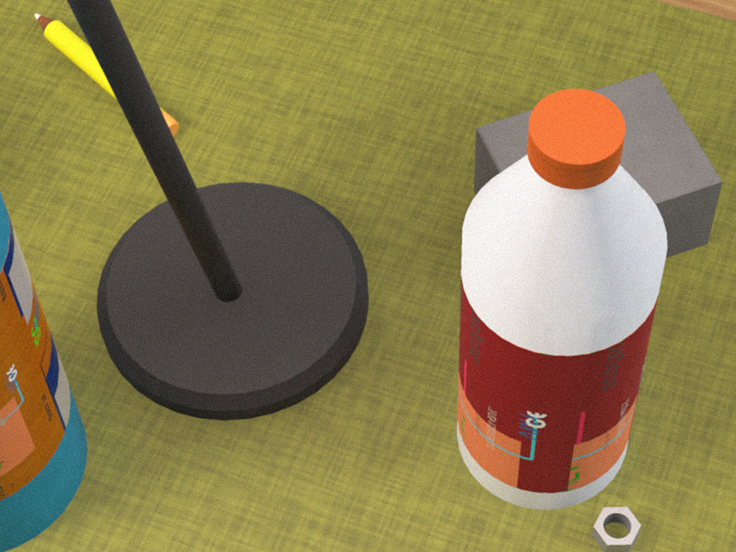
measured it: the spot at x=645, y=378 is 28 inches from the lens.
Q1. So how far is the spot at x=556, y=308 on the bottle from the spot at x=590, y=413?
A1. ~2.8 inches

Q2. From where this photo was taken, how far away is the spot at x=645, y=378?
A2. 28 inches

